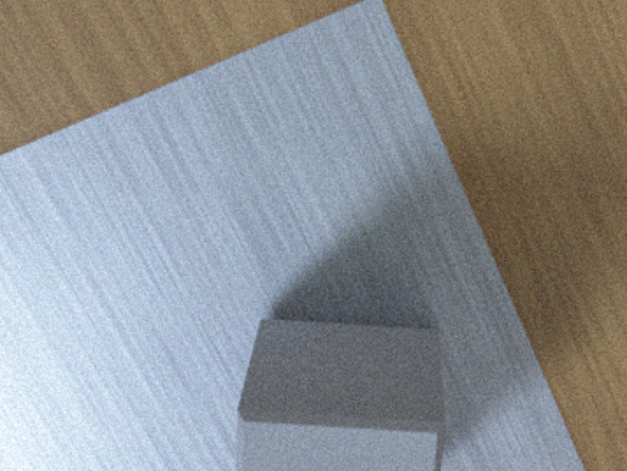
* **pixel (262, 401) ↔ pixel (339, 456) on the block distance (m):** 0.016
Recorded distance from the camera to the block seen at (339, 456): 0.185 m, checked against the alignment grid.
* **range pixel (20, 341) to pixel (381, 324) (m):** 0.074
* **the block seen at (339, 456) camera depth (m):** 0.185
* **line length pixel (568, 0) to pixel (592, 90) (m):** 0.018
